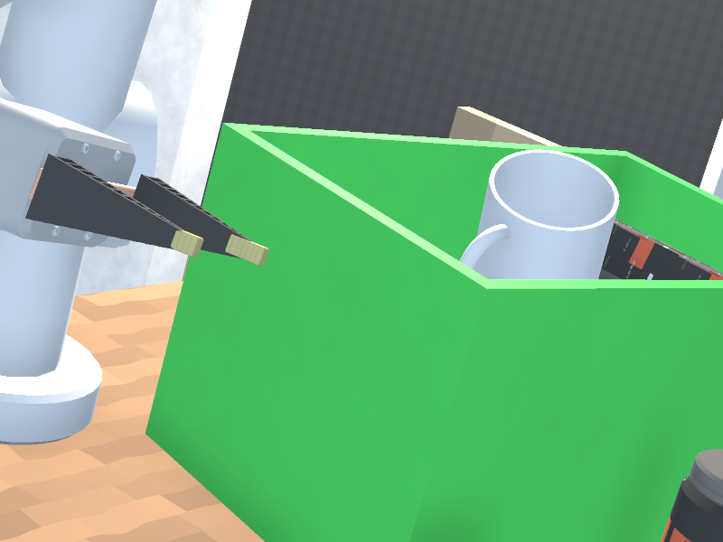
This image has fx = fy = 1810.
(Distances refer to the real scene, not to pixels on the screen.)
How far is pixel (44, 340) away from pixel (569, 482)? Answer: 345 millimetres
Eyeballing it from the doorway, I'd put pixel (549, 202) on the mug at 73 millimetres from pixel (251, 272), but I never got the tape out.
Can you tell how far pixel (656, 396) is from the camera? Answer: 1088 millimetres
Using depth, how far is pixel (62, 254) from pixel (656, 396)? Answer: 377 millimetres
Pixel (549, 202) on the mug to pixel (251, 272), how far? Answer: 219 millimetres
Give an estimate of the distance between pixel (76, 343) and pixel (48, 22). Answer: 260 millimetres
